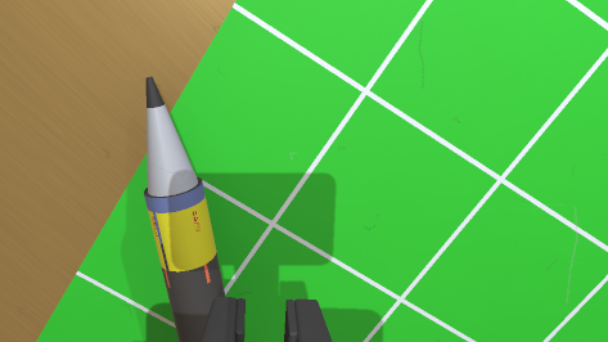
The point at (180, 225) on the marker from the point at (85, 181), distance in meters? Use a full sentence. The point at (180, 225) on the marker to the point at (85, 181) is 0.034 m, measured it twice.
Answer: A straight line from the point at (180, 225) on the marker to the point at (85, 181) would be 0.034 m long.
